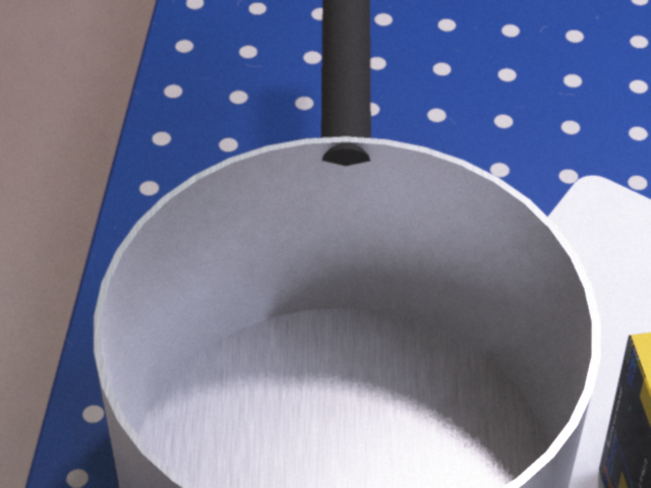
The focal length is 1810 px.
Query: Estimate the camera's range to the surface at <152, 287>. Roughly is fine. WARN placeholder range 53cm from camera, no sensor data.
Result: Roughly 78cm
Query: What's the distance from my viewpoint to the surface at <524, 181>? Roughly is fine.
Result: Roughly 92cm
